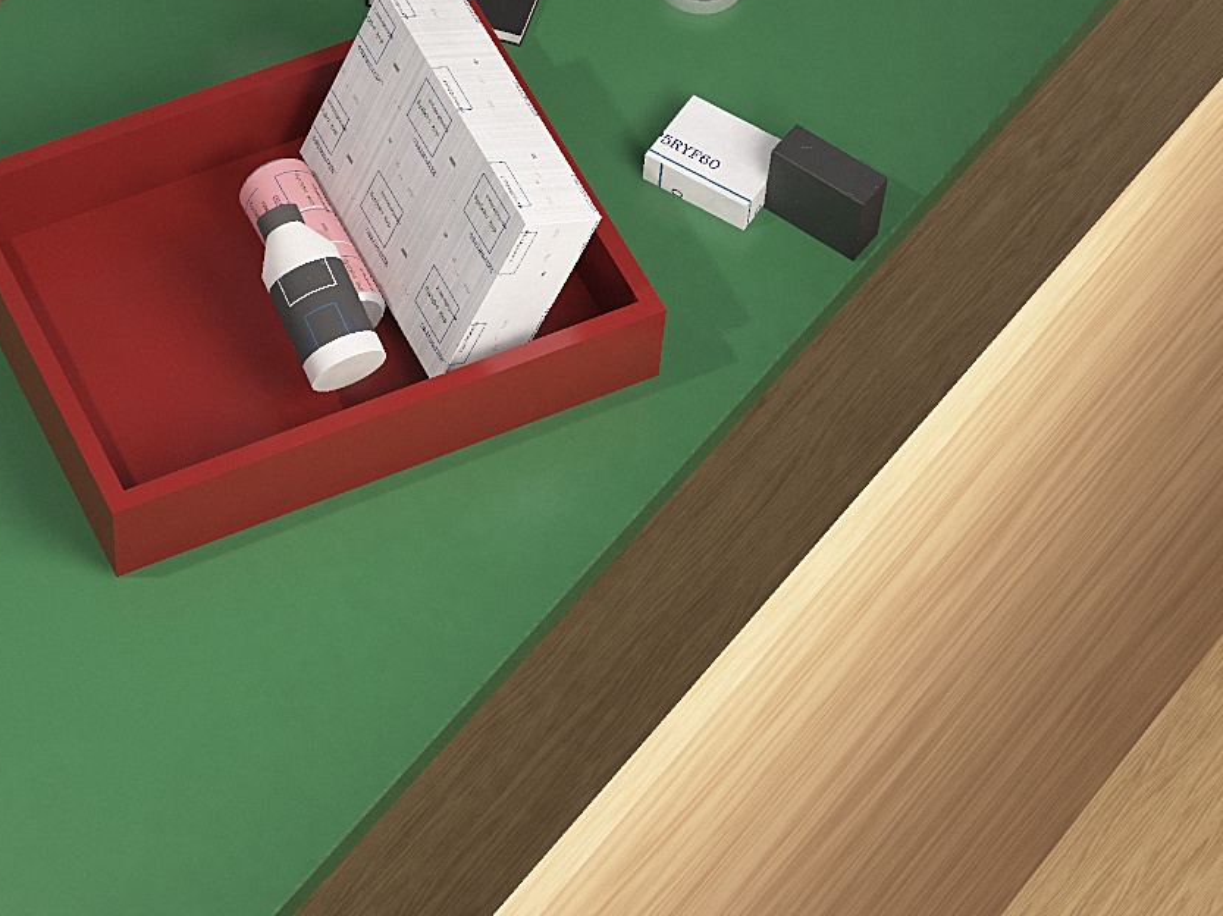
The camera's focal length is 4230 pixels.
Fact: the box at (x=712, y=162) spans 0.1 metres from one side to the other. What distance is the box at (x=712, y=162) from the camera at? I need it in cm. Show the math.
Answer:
True size ~ 10.0 cm (as stated)
Edges: (662, 133), (765, 186)
Size in pixels = sqrt((765 - 662)**2 + (186 - 133)**2) = 116 px
Depth = focal length * true size / size in pixels = 4230 * 10.0 / 116 = 364.7 cm
